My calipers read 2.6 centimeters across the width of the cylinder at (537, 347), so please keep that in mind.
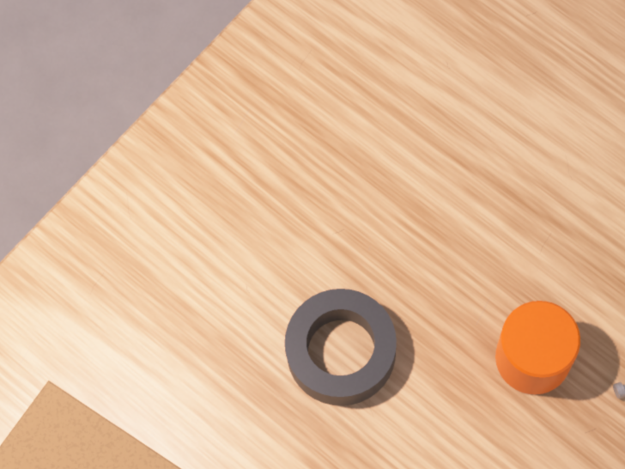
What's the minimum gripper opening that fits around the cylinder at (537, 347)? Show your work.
Actual size ≈ 2.6 cm (given)
There's nothing to calculate: the width is 2.6 cm.
